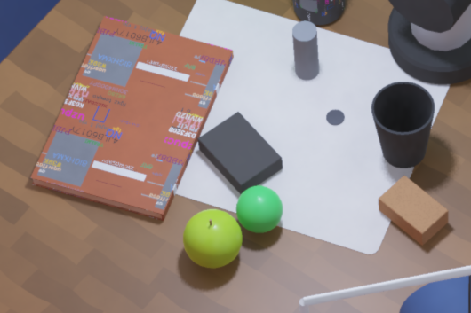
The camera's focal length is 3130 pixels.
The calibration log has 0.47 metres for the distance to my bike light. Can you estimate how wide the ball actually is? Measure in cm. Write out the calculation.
Distance ~ 356.1 cm
Edges: (236, 209), (283, 209)
Size in the image = 283 - 236 = 47 px
Physical size = distance * size in the image / focal length = 356.1 * 47 / 3130 = 5.3 cm
